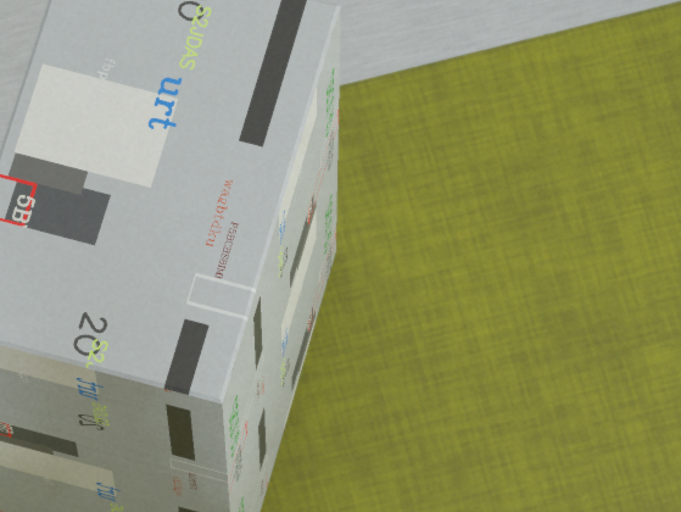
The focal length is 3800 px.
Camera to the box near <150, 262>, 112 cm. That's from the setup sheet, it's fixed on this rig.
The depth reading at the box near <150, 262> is 112 cm.
